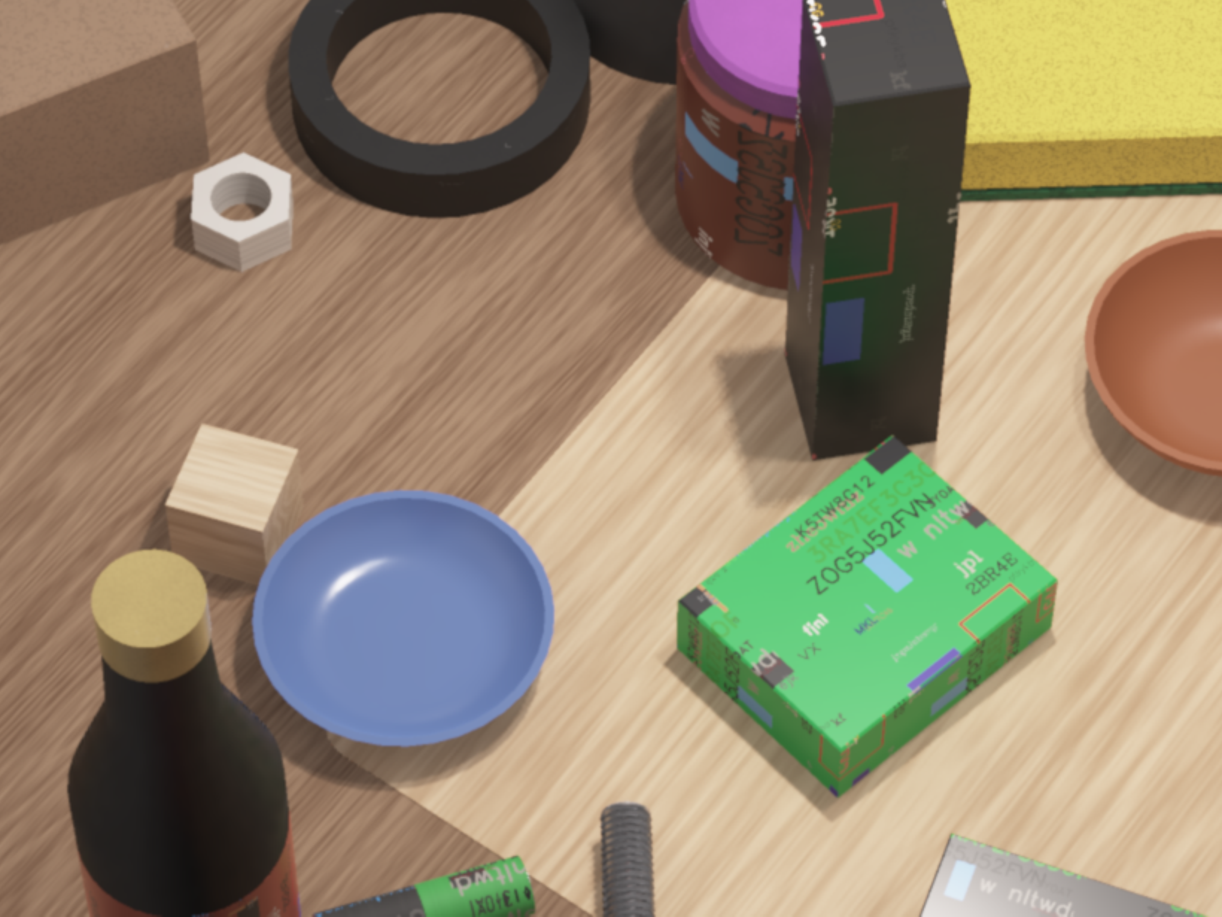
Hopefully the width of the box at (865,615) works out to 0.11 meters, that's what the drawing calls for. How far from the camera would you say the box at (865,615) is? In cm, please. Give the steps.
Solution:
Actual size ≈ 9.7 cm
Edges: (744, 710), (986, 516)
Size in the image = sqrt((986 - 744)^2 + (710 - 516)^2) = 310 px
Focal length ≈ 4750 px
Distance = focal length * actual size / size in the image = 4750 * 9.7 / 310 = 148.6 cm
